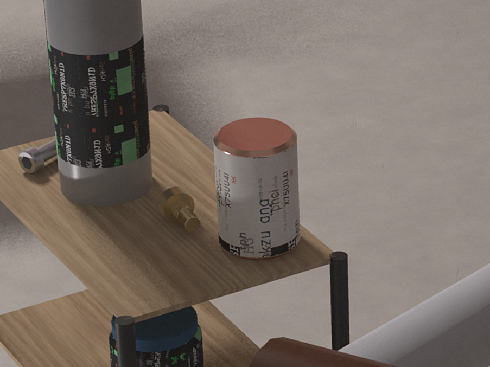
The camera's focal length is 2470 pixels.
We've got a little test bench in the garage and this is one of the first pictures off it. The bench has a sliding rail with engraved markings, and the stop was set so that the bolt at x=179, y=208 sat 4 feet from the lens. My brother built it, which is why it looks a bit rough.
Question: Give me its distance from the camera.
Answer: According to the information above, 4 feet.

